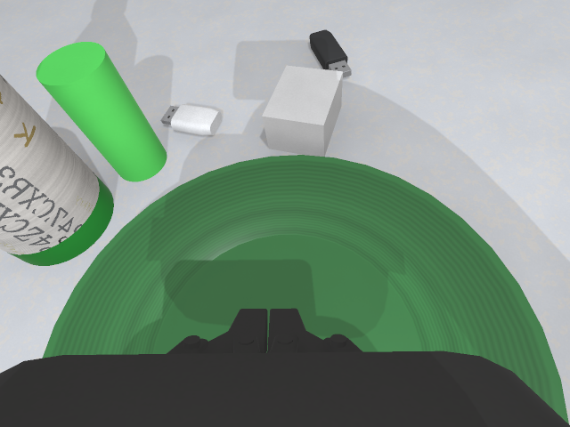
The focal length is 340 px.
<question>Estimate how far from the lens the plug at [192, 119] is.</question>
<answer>8.4 in.</answer>
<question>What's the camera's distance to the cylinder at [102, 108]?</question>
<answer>6.3 in.</answer>
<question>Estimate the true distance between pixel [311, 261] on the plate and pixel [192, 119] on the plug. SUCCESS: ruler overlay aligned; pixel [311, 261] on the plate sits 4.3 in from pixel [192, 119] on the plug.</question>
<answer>4.3 in.</answer>
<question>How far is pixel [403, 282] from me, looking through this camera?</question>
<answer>5.3 in.</answer>
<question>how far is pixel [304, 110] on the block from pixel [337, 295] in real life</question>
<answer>3.5 in.</answer>
